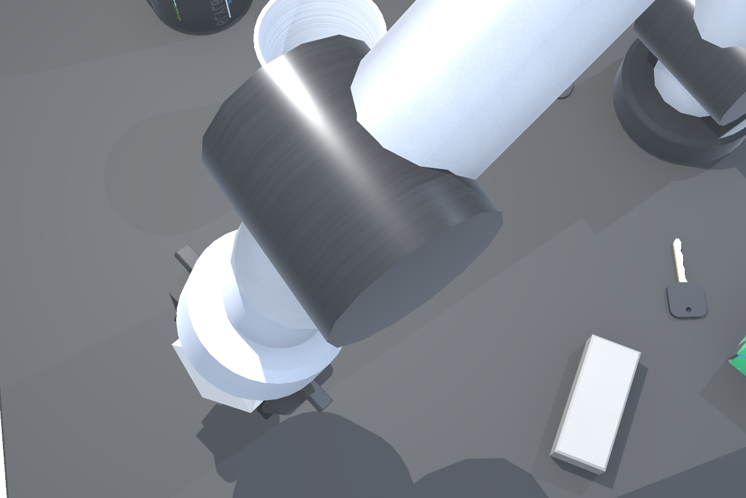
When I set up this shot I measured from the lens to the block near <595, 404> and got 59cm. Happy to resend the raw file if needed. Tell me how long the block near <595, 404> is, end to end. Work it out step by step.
Depth = 59.0 cm, as given
Edge pixels: (576, 465), (616, 342)
Size in pixels = sqrt((616 - 576)^2 + (465 - 342)^2) = 129 px
Focal length: about 910 px
Real size = depth * size in pixels / focal length = 59.0 * 129 / 910 = 8.4 cm
